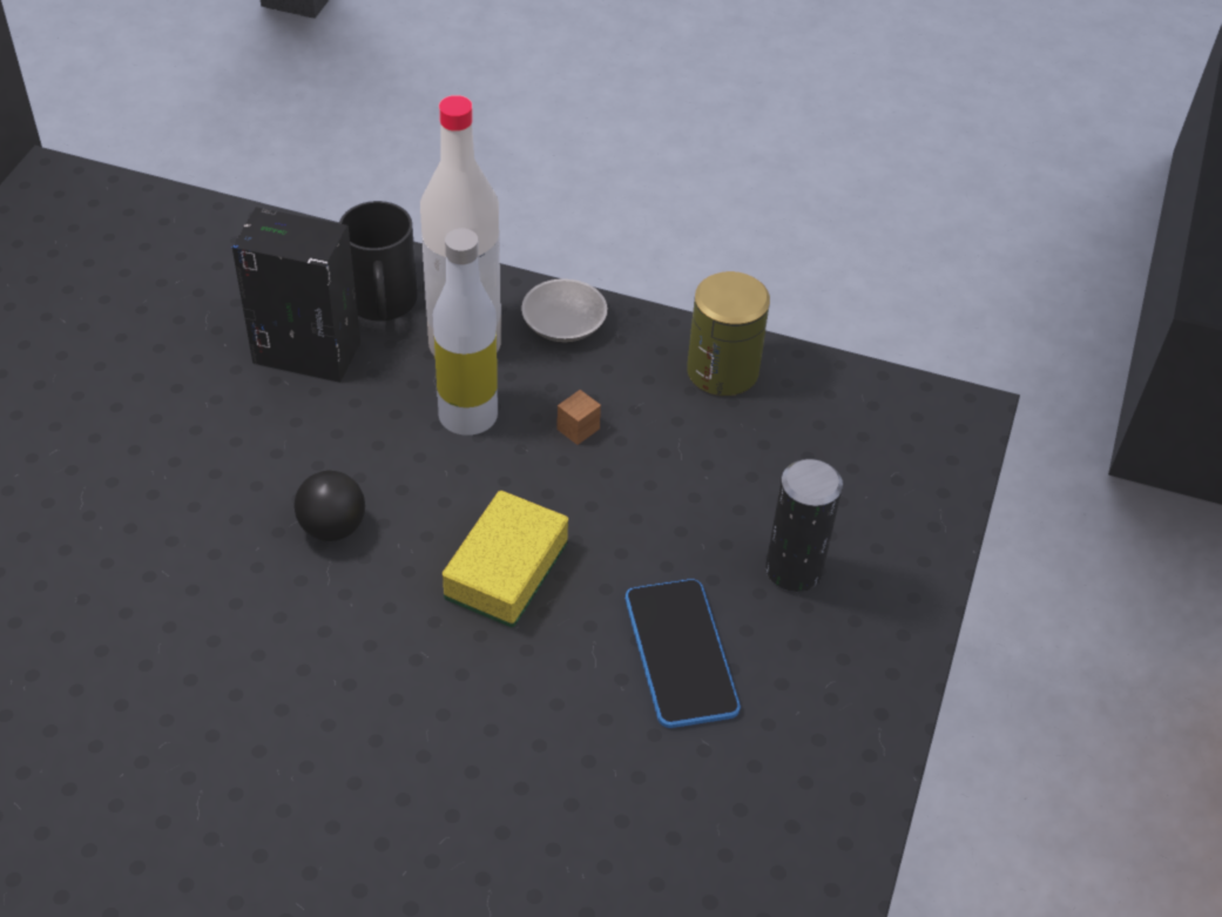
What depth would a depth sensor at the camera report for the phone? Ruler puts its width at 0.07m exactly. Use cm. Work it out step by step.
True span = 7.0 cm (your figure)
Opposite edges: (643, 663), (719, 642)
Apparent span = √((719 − 643)² + (663 − 642)²) = 79 px
Focal length ≈ 1670 px
Depth = focal length × true span ÷ apparent span = 1670 × 7.0 ÷ 79 = 148.0 cm
